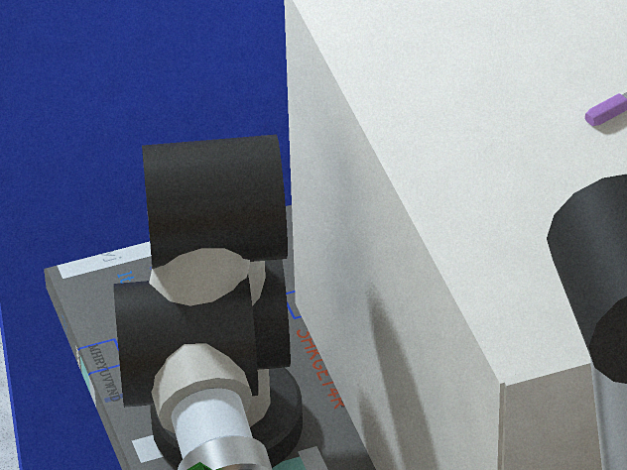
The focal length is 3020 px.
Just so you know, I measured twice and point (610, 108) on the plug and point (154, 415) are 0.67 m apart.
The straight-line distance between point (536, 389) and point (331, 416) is 0.65 m.
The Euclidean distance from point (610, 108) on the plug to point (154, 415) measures 0.67 m.
